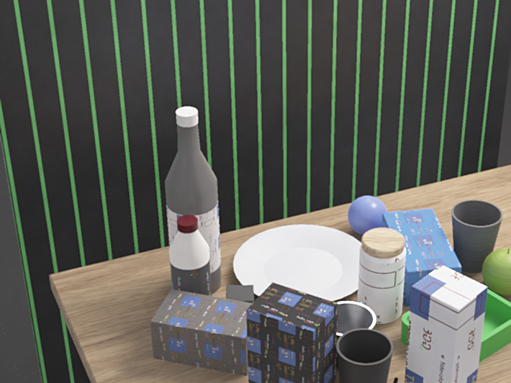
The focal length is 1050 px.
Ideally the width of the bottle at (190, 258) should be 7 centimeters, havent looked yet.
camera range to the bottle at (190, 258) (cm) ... 151
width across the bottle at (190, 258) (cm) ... 6
